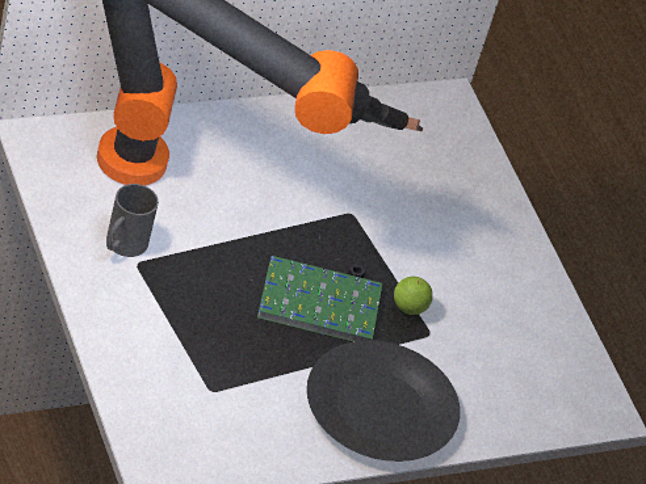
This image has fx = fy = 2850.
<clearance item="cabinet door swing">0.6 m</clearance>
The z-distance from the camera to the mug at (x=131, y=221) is 4.93 m.
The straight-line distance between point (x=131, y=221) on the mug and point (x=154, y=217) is 0.04 m.
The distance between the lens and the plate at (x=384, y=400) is 4.89 m.
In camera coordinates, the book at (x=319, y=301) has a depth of 4.99 m.
